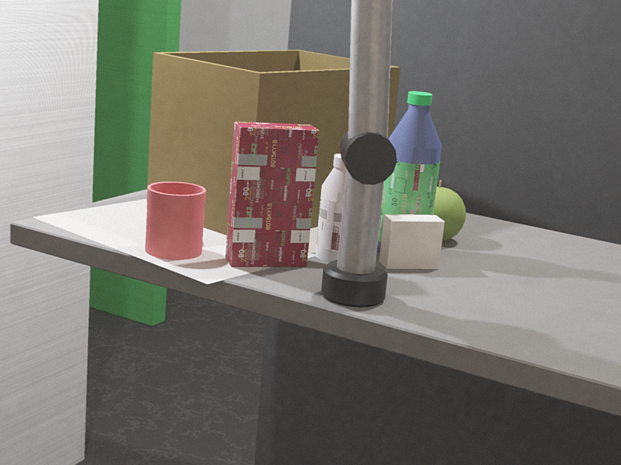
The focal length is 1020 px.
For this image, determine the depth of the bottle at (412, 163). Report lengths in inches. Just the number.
50.4
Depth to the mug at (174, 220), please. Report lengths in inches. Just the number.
47.7
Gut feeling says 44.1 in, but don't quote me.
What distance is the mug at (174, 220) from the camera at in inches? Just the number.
47.7
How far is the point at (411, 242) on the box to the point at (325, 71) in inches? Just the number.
10.6
